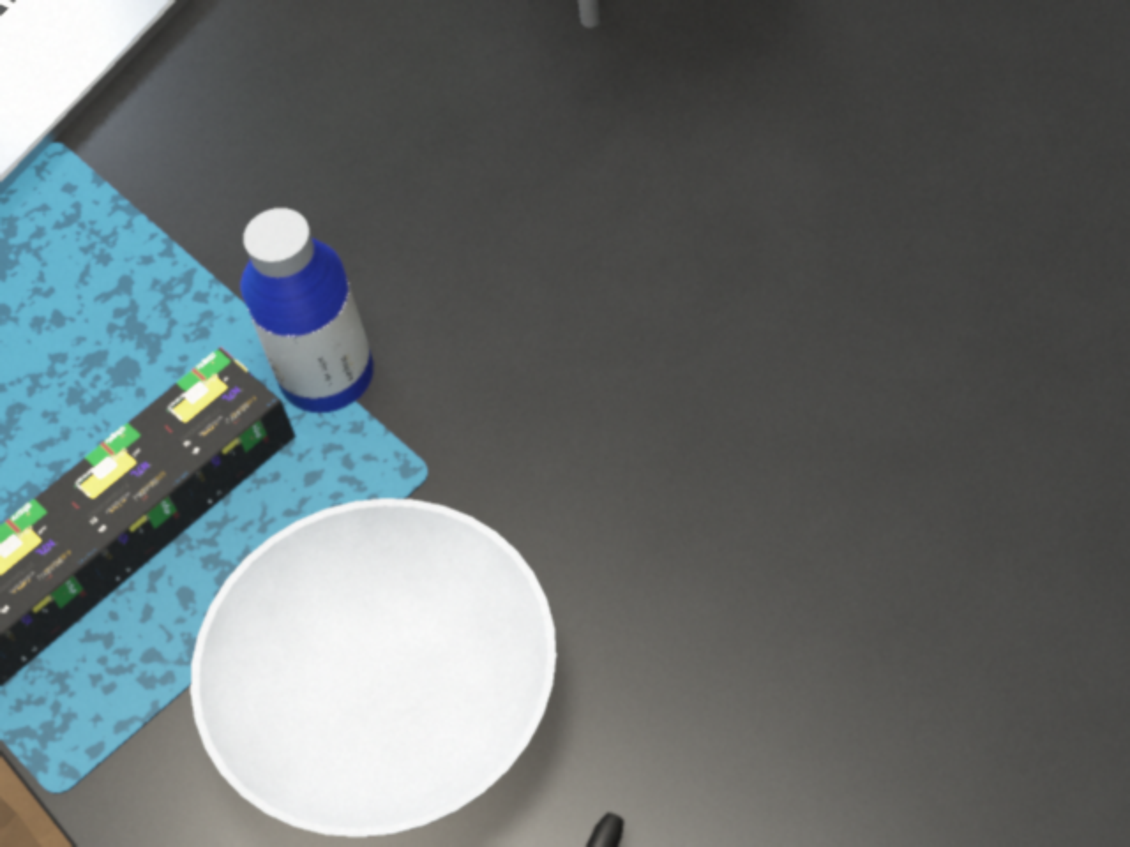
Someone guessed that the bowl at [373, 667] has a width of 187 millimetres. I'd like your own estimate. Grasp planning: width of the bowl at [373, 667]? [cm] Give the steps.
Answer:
Distance ~ 86.2 cm
Edge pixels: (193, 667), (553, 667)
Span in pixels = 553 - 193 = 360 px
Focal length ~ 1960 px
Real span = distance * span in pixels / focal length = 86.2 * 360 / 1960 = 15.8 cm
